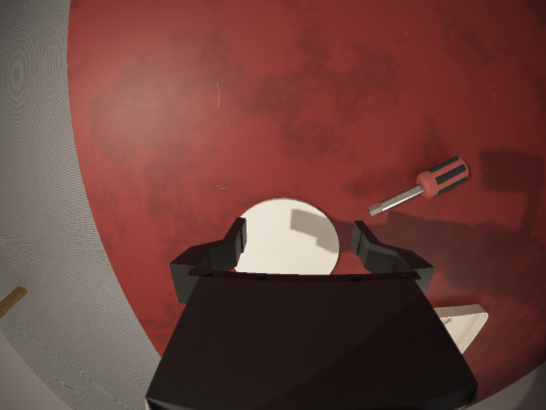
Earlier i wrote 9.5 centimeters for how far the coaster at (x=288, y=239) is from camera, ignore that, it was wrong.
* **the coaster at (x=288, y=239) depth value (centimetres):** 19.5
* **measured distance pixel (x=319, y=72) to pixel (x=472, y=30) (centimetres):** 15.2
